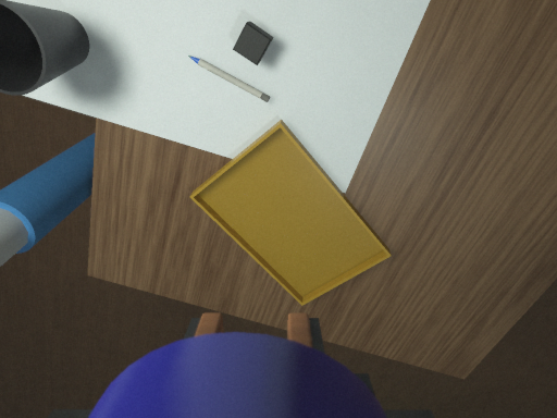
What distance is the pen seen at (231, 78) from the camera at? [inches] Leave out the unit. 16.2
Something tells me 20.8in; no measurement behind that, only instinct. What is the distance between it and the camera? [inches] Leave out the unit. 16.2
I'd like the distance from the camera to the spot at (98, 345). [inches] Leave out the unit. 66.8
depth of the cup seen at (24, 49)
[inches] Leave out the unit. 15.3
